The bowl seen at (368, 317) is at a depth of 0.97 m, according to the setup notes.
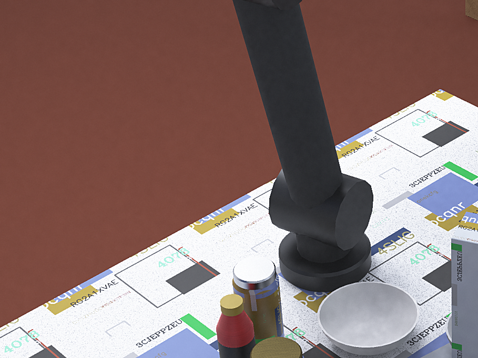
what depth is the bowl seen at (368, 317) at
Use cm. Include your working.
Depth = 97.0 cm (given)
Answer: 97.0 cm
